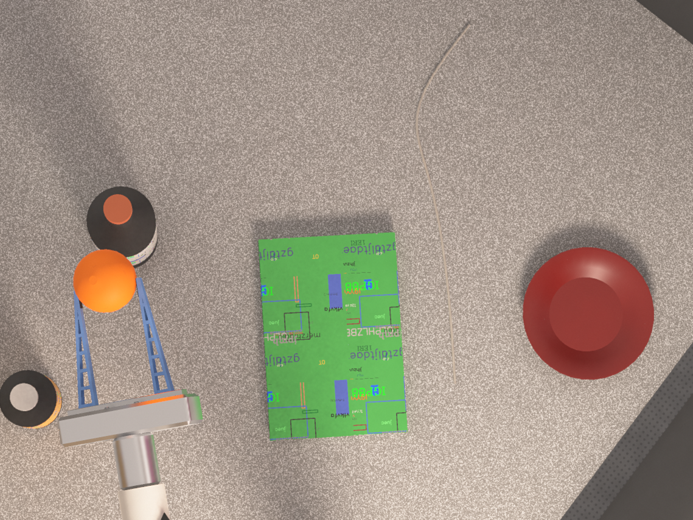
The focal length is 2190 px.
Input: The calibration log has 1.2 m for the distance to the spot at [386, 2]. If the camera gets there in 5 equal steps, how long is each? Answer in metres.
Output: 0.24 m
